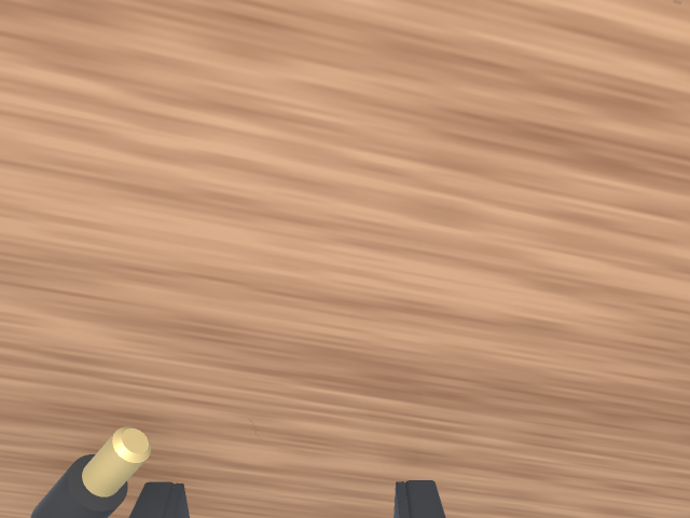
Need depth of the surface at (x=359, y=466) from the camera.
5 inches
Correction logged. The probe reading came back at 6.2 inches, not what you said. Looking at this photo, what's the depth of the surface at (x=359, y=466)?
6.2 inches
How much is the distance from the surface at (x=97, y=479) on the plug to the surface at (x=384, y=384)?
2.9 inches
